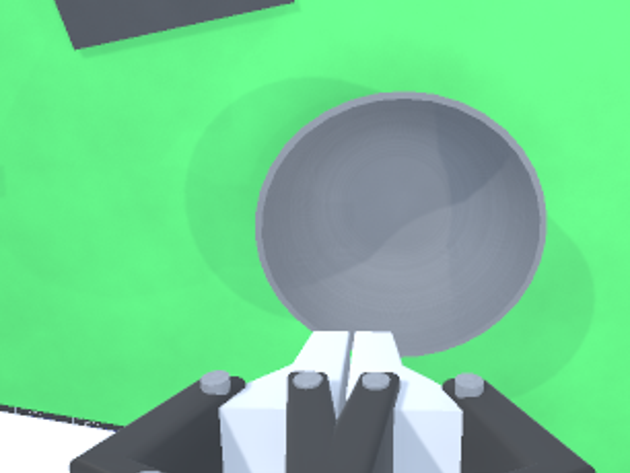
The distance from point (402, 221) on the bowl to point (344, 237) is 3cm.
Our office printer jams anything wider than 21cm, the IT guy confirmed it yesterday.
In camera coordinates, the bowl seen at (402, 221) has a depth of 27cm.
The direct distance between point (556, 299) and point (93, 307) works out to 27cm.
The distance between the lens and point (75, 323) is 32cm.
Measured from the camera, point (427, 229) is 27cm away.
